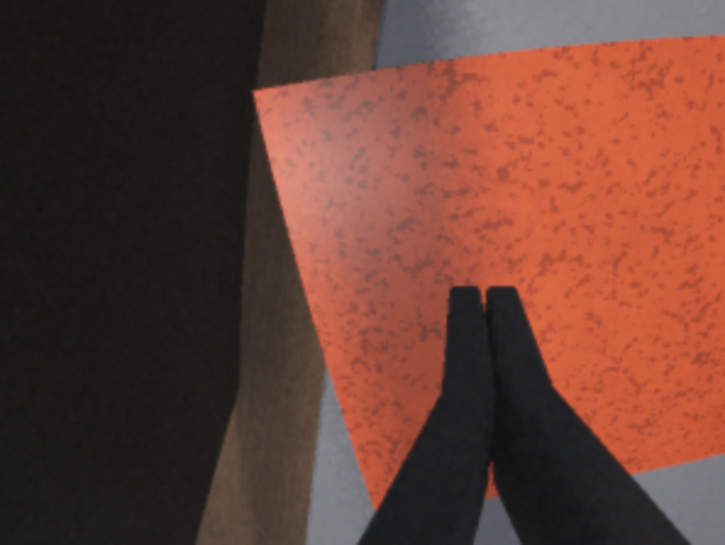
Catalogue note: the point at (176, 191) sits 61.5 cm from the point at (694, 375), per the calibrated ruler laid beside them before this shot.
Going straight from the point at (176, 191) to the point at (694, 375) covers 61.5 cm.
